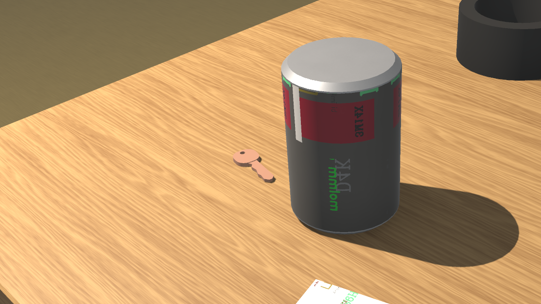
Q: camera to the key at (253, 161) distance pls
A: 57.7 cm
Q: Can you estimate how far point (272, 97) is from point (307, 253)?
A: 21.9 cm
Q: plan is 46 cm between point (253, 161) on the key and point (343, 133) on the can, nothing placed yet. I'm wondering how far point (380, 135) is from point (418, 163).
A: 11.2 cm
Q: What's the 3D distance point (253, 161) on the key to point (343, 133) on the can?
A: 13.7 cm
